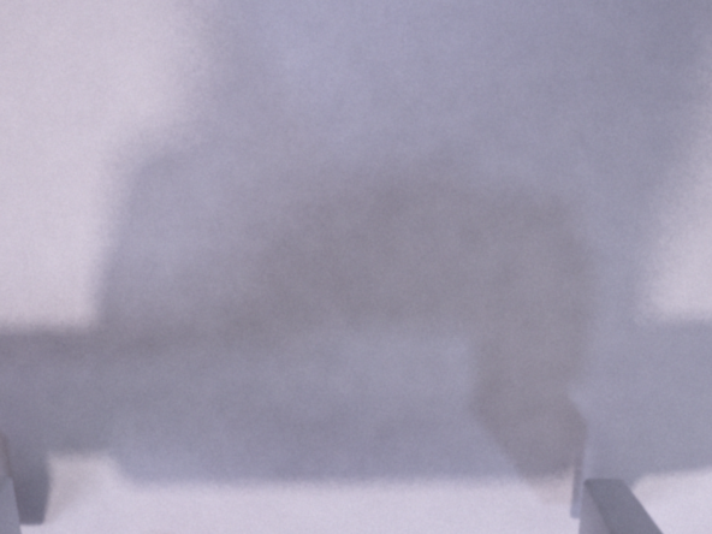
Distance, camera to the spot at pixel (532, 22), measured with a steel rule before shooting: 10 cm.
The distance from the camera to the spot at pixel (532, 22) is 10 cm.
